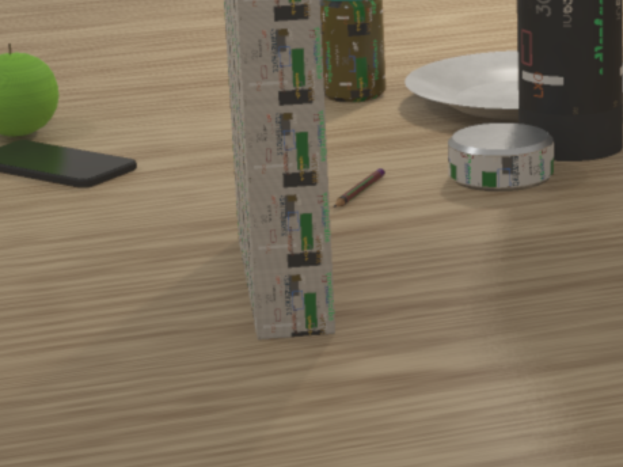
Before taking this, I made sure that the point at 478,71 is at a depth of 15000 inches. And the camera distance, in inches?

I think there's been a mix-up: it looks like 72.3 inches, not 15000 inches.

